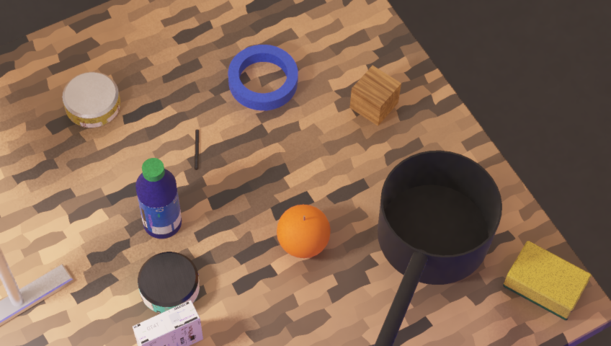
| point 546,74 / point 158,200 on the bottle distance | 1.4 meters |
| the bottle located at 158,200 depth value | 1.6 meters |
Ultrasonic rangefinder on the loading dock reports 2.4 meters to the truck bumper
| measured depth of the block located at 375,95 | 1.8 meters |
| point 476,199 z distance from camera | 1.8 meters |
